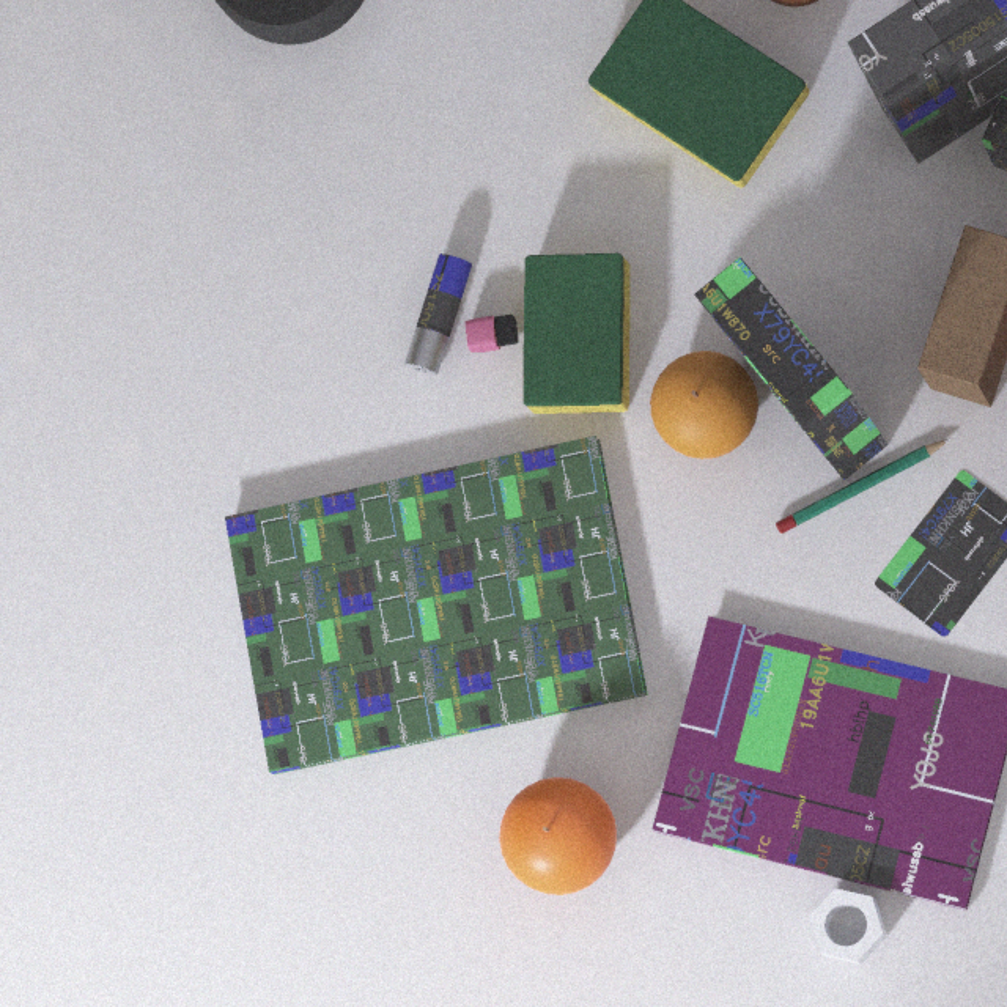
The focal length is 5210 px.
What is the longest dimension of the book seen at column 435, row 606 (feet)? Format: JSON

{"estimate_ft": 0.8}

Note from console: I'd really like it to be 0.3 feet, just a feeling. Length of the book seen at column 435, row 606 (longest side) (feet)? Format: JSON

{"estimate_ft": 0.8}

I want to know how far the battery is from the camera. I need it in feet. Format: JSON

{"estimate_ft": 10.2}

